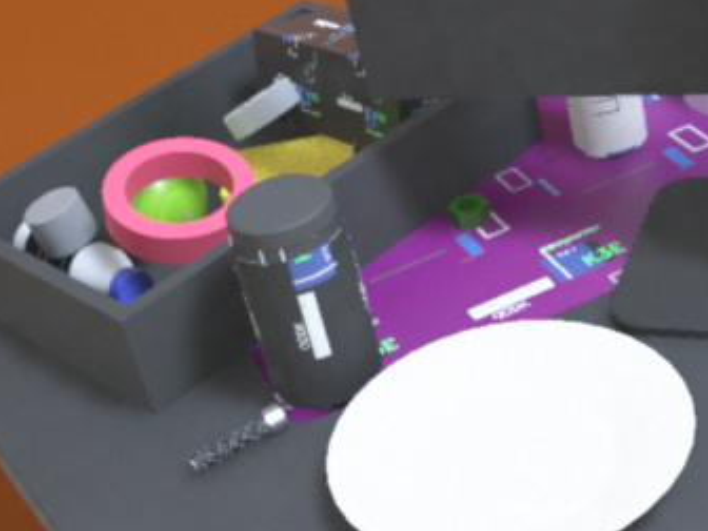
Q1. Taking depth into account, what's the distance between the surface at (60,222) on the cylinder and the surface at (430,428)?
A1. Around 32.7 centimeters.

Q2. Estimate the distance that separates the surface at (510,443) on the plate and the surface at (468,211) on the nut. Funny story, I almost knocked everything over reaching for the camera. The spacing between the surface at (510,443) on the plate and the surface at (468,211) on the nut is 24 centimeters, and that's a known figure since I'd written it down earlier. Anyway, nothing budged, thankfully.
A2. I get 24 centimeters.

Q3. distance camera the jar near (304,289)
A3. Depth: 88.5 centimeters.

